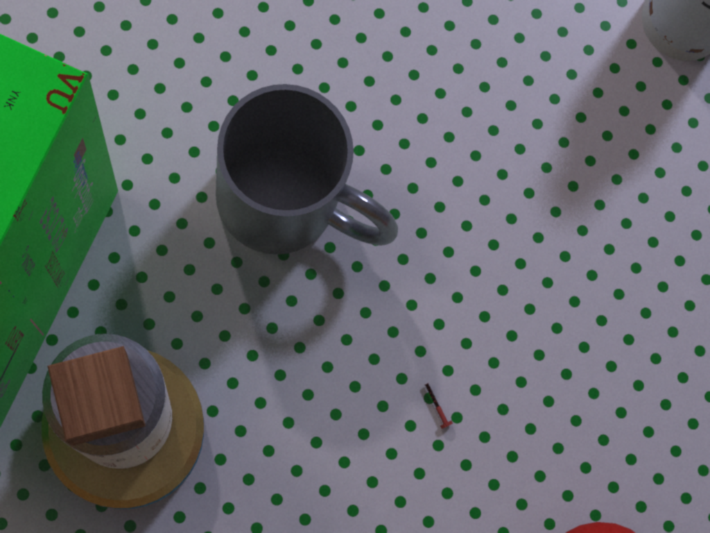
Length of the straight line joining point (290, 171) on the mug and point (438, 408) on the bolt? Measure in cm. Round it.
Looks like 16cm.

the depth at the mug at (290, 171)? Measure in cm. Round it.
Its depth is about 80cm.

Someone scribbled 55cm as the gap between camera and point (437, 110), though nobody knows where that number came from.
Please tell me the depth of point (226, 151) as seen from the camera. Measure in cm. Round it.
75cm from the camera.

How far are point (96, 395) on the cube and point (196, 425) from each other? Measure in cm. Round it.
roughly 17cm

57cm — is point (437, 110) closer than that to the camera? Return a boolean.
false

